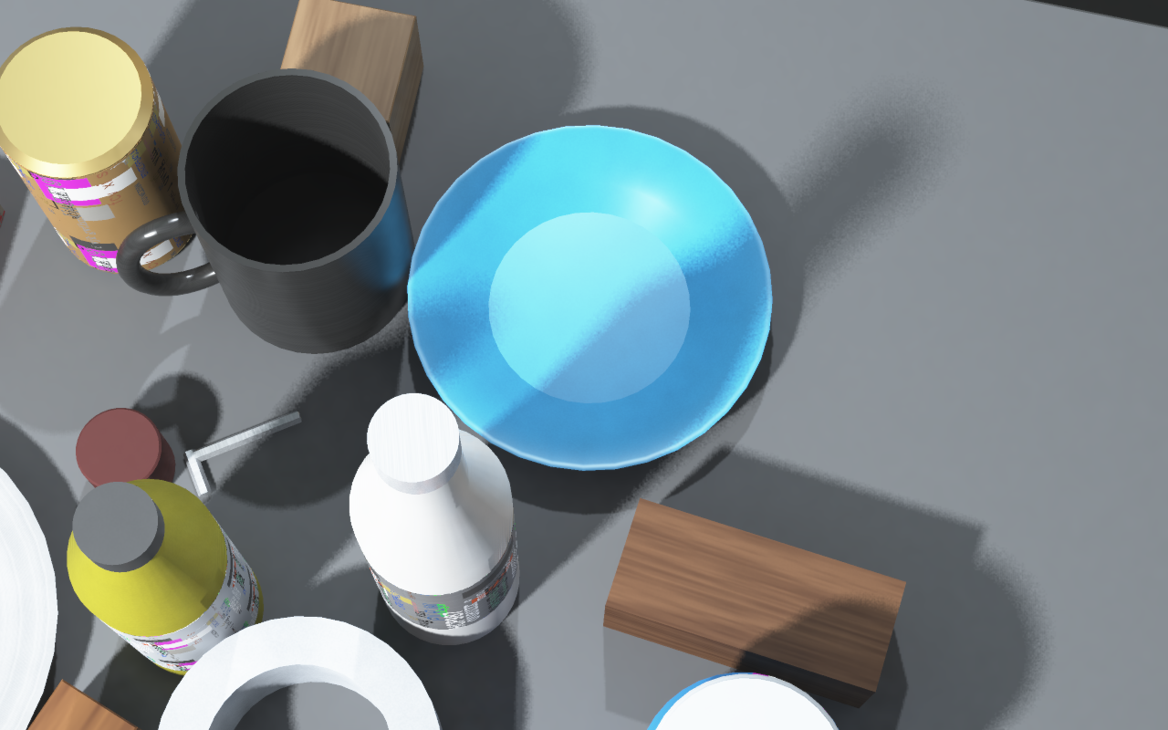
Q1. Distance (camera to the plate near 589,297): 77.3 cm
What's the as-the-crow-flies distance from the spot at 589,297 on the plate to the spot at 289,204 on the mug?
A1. 12 cm

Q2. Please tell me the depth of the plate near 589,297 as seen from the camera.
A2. 77.3 cm

